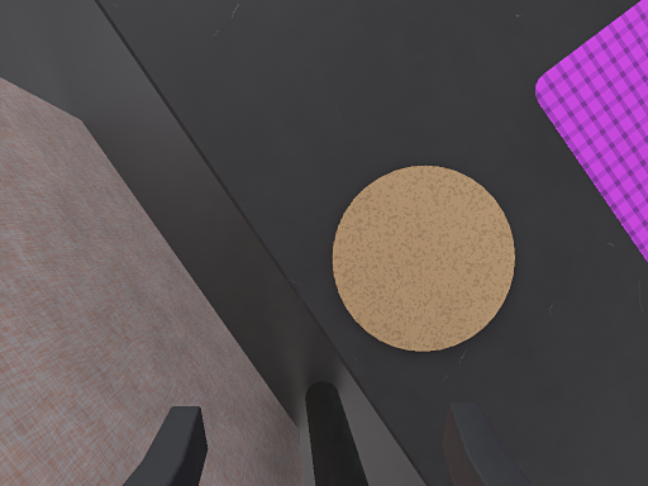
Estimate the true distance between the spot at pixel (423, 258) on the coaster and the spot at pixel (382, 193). They're about 0.041 metres apart.
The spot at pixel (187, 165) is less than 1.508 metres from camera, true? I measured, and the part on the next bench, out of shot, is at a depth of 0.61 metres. Yes.
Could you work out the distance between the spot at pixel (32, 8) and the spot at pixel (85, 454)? About 1.14 metres apart.
